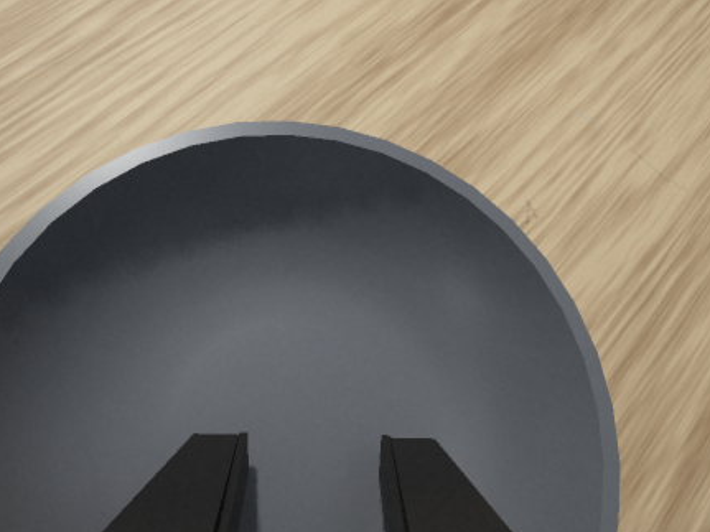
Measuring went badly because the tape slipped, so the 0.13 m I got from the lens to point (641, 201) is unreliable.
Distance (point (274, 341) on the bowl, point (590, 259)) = 0.077 m.
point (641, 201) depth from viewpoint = 0.161 m.
